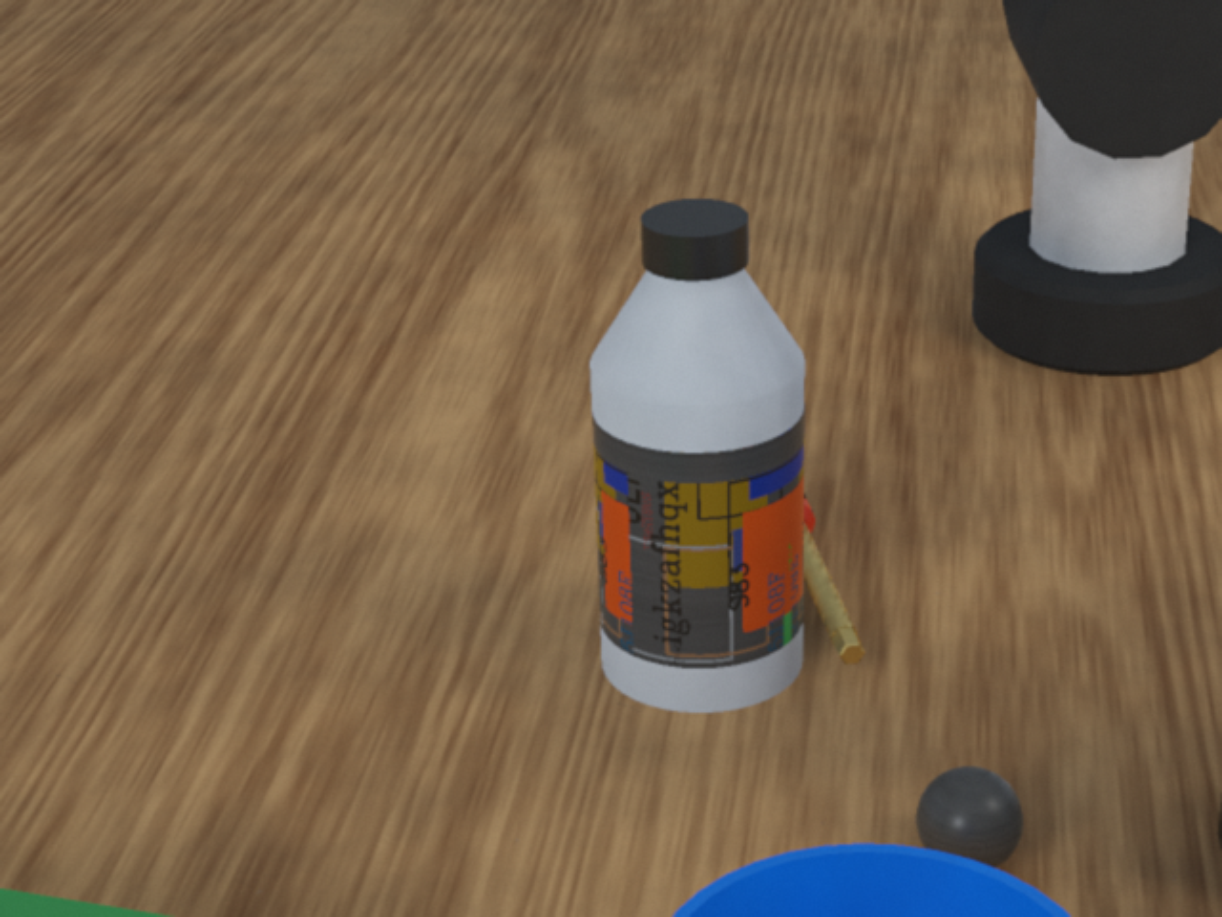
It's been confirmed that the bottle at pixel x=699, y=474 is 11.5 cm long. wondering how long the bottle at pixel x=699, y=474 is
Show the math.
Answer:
Physical size = 11.5 cm (as stated)
There's nothing to calculate: the length is 11.5 cm.
